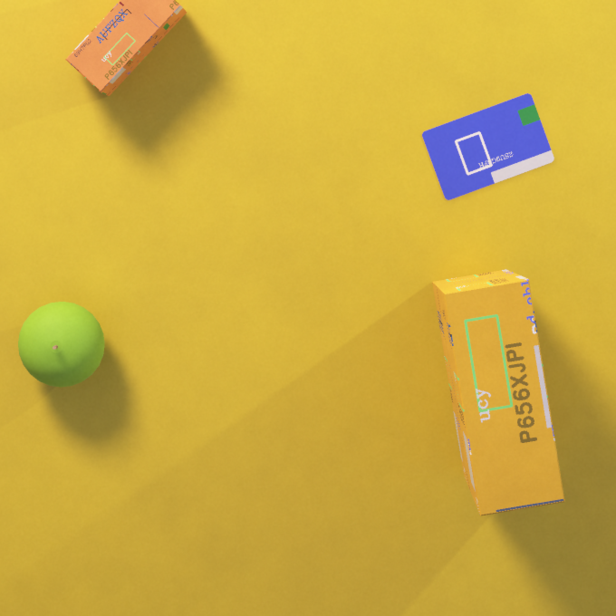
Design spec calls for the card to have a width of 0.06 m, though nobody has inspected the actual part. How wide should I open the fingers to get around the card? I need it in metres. Around 0.05 metres, I'd say.
